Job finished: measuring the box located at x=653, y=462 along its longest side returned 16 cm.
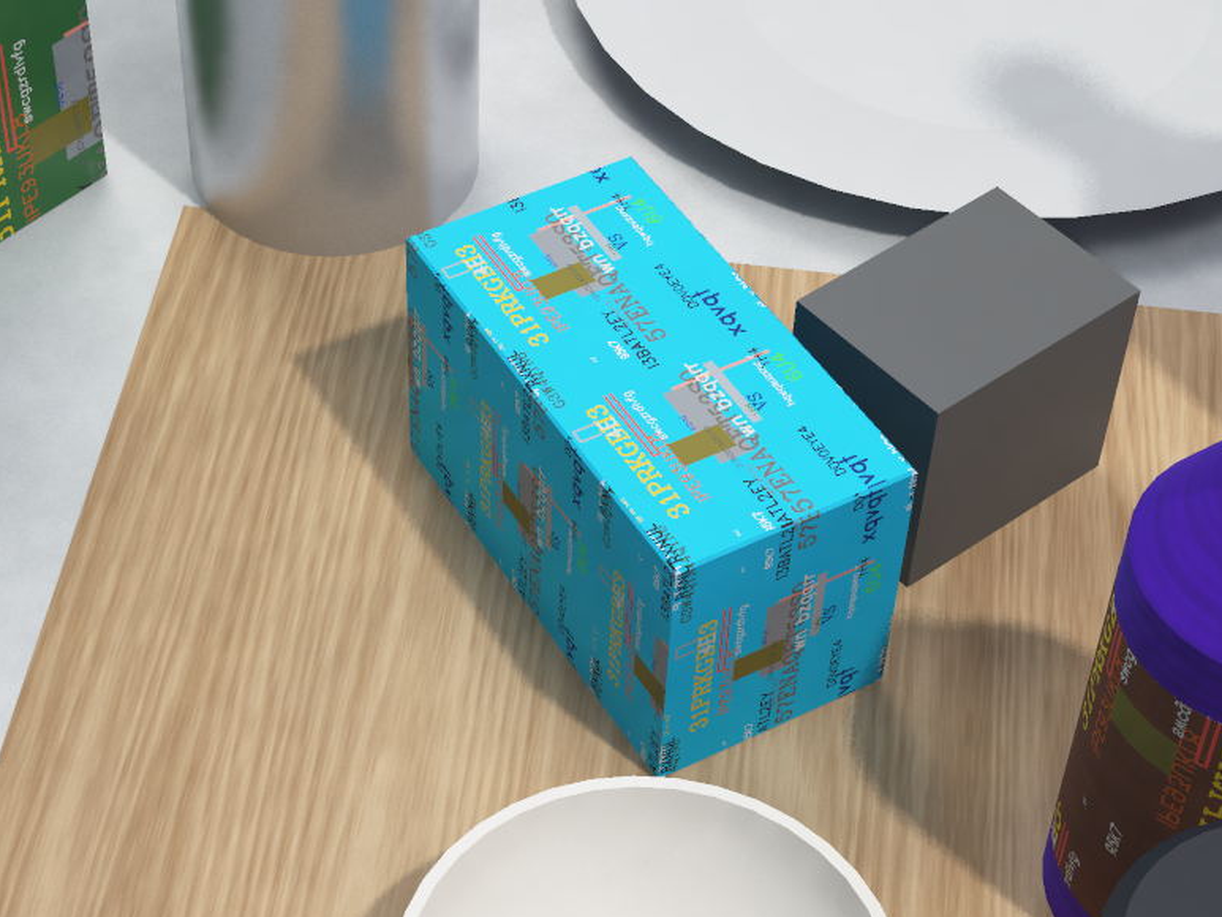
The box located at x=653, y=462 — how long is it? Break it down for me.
True size ~ 16.0 cm (as stated)
So the length is 16.0 cm.
